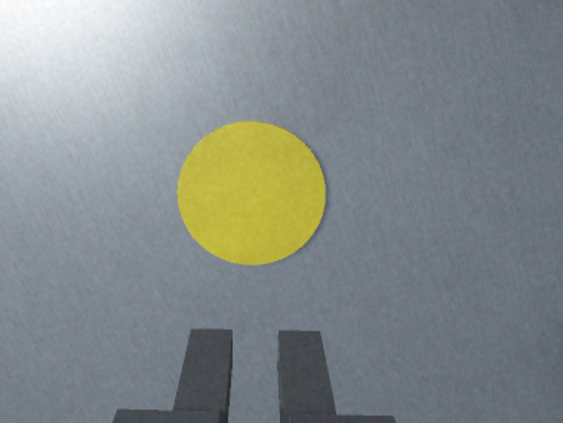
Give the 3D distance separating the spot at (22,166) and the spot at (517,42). I get 302 millimetres.
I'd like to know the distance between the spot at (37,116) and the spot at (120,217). I get 80 millimetres.
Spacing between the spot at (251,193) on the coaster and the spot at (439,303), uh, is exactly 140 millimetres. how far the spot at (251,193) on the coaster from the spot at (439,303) I'll go with the given 140 millimetres.
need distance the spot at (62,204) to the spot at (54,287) 59 millimetres
